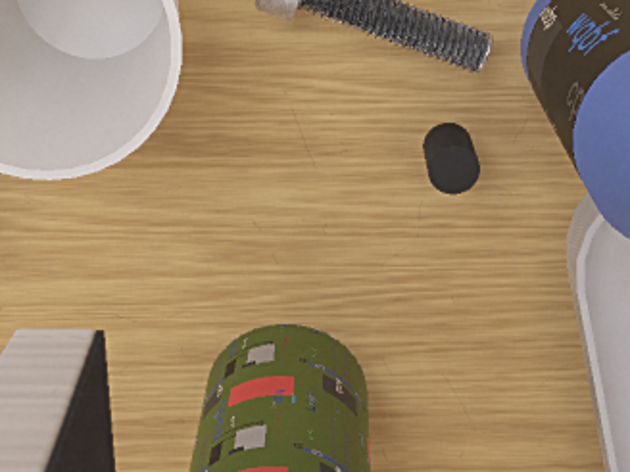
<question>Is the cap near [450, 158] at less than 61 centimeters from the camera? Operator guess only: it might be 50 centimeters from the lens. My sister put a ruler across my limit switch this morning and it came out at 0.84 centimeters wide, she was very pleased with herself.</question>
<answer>Yes</answer>
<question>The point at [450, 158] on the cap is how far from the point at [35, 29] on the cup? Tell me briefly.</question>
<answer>Just about 16 centimeters.</answer>
